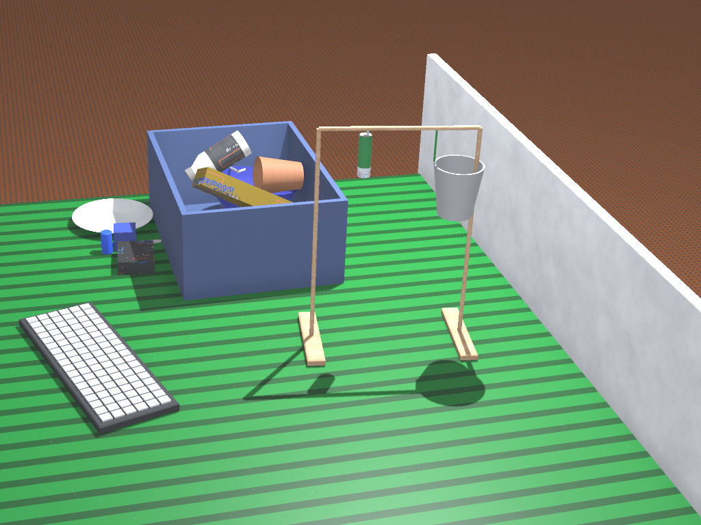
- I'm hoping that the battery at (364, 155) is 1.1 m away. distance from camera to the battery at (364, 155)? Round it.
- 1.9 m
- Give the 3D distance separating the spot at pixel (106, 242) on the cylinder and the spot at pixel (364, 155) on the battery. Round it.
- 0.6 m
